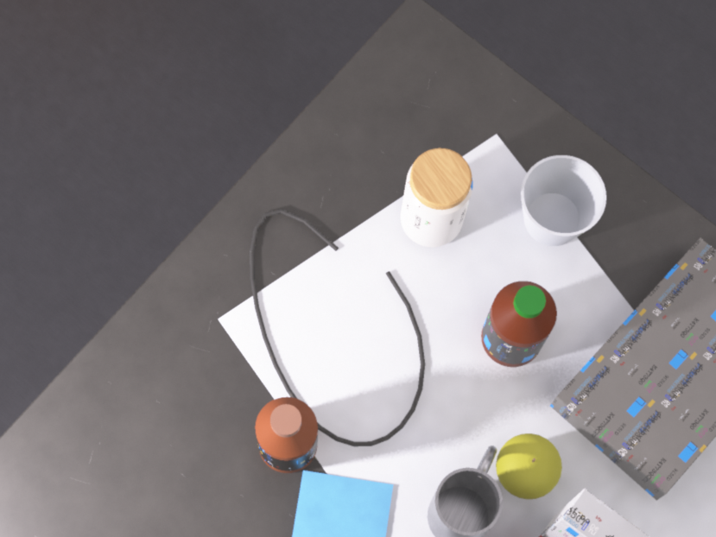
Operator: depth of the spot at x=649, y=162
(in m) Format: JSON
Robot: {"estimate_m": 2.73}
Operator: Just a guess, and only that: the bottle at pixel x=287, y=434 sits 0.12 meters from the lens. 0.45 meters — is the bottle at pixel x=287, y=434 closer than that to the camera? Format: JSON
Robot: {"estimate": false}
